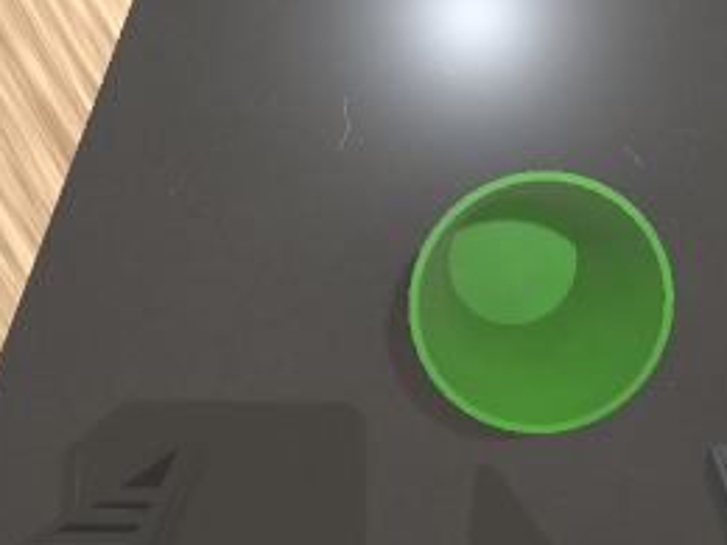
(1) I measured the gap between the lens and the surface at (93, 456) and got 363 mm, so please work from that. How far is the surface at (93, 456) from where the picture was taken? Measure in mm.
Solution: The camera sees the surface at (93, 456) at a depth of 363 mm.
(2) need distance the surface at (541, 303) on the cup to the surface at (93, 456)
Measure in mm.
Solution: The surface at (541, 303) on the cup and the surface at (93, 456) are 210 mm apart.
